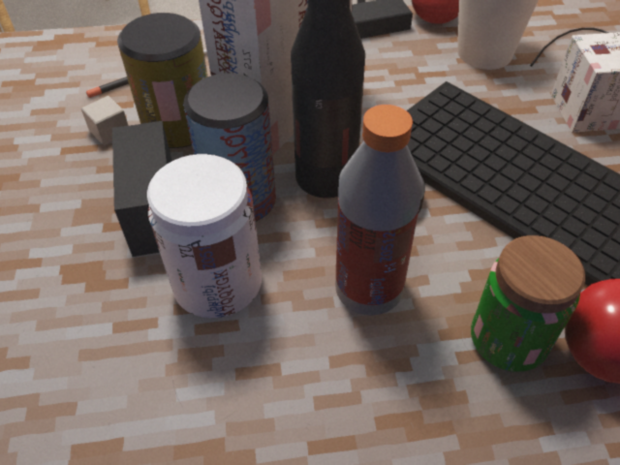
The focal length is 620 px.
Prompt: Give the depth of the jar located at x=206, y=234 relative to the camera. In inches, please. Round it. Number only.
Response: 17

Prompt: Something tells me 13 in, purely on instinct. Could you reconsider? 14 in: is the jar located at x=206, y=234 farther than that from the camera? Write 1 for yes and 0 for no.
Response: 1

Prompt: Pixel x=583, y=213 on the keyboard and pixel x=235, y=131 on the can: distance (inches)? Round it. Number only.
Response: 12

